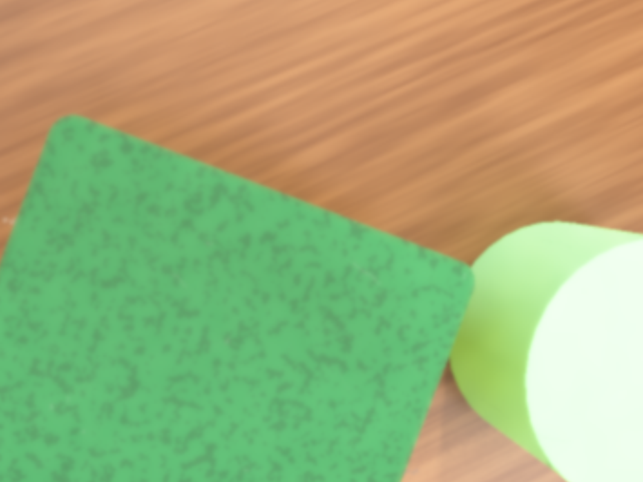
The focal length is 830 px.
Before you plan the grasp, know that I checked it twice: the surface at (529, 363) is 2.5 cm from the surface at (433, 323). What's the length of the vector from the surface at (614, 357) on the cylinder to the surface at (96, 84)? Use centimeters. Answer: 11.4 cm
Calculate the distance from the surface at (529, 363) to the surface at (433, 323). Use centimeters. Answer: 2.5 cm
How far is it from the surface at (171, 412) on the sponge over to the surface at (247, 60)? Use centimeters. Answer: 7.8 cm
